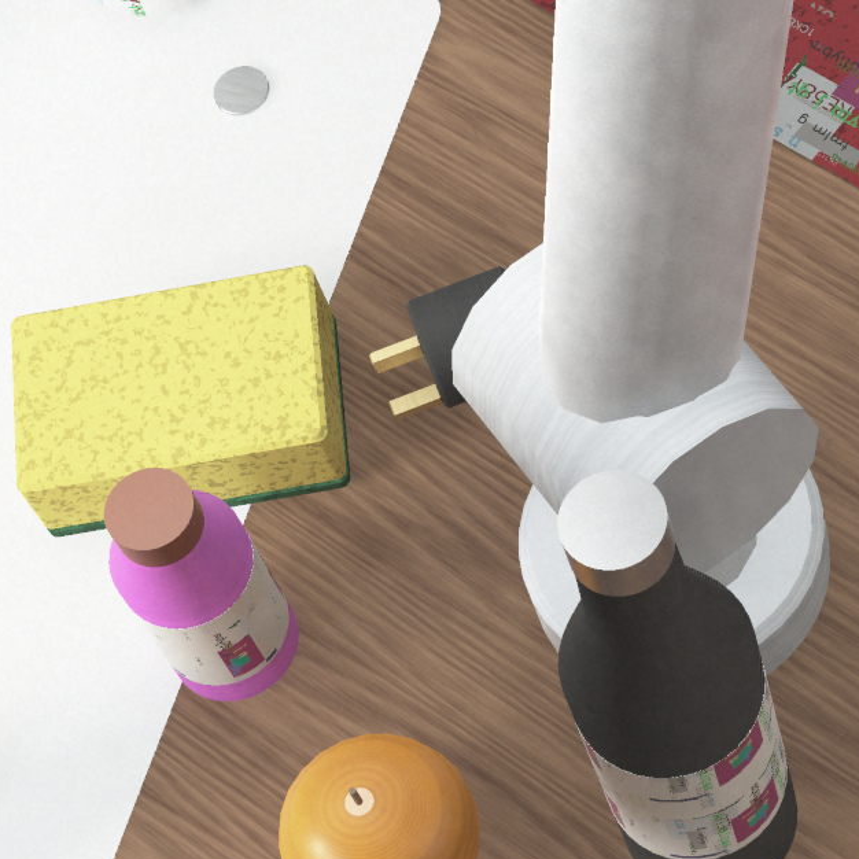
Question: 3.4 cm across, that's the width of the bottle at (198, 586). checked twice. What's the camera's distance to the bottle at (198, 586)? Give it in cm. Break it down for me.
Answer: True size ≈ 3.4 cm, as given
Edge pixels: (137, 619), (255, 546)
Size in pixels = √((255 - 137)² + (619 - 546)²) = 139 px
Focal length ≈ 2920 px
Distance = focal length × true size / size in pixels = 2920 × 3.4 / 139 = 71.4 cm
